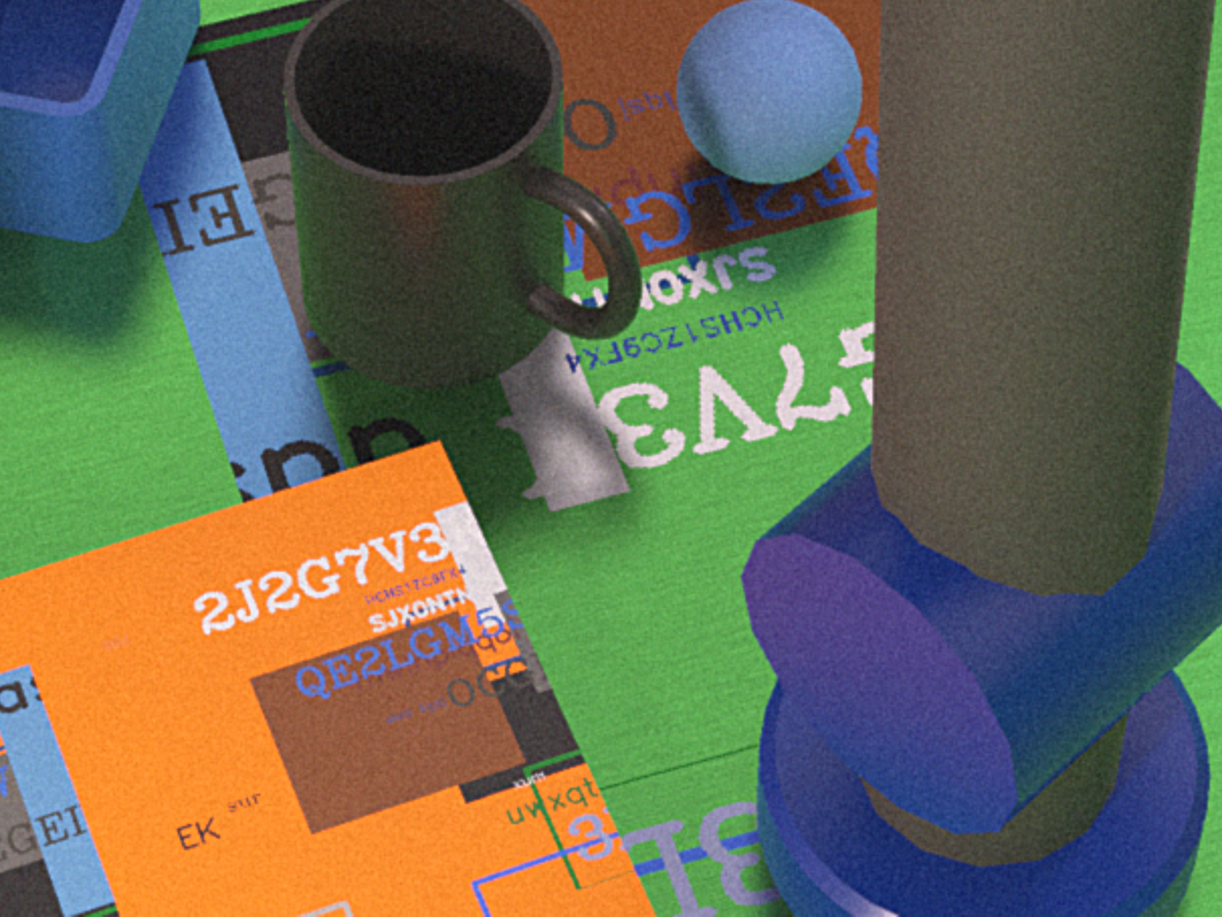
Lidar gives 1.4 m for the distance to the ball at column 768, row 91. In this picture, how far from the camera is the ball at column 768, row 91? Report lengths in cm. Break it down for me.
Distance from the camera ≈ 140.0 cm (as stated)
So the depth is 140.0 cm.
